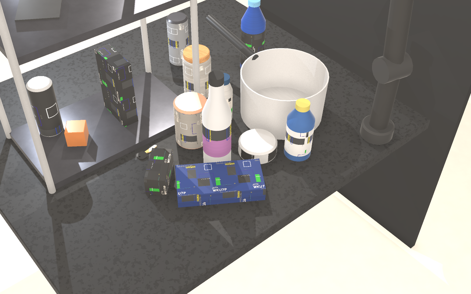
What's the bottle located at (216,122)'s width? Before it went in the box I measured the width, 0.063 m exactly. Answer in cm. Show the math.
Physical span = 6.3 cm (given)
So the width is 6.3 cm.
